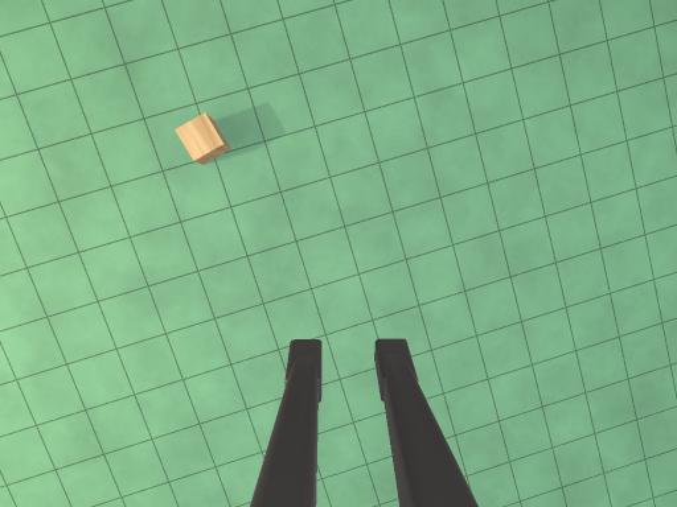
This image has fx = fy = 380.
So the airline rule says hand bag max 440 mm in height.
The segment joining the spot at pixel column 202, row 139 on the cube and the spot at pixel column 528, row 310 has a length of 322 mm.
